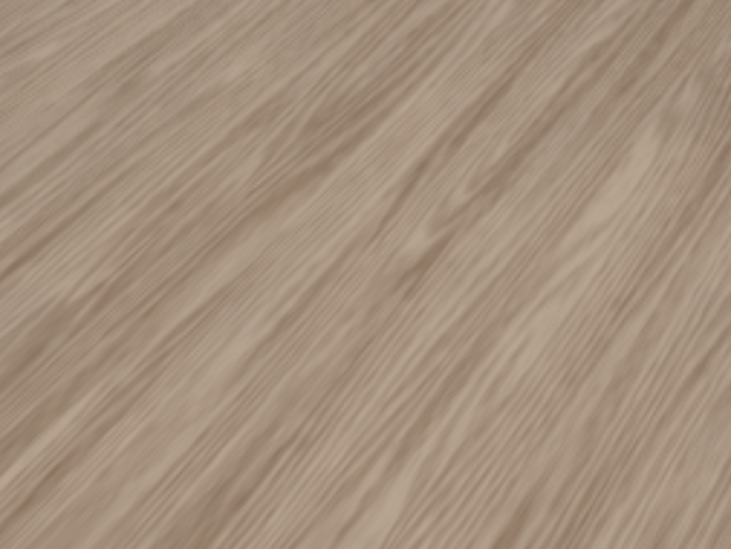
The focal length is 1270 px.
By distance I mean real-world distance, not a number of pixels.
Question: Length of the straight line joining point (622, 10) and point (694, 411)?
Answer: Straight line: 28.2 cm.

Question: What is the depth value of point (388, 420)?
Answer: Roughly 51.7 cm from the viewpoint.

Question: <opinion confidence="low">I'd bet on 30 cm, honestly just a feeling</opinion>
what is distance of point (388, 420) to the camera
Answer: 51.7 cm or so.

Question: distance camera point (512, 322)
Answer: Roughly 54.9 cm.

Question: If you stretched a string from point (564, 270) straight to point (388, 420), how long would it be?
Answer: 11.3 cm

